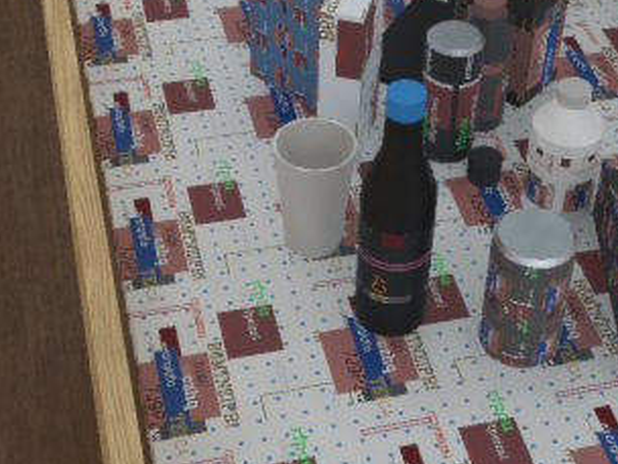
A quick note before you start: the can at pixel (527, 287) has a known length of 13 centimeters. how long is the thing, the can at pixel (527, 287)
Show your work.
True size = 13.0 cm (as stated)
No estimate is needed, so the answer is 13.0 cm.
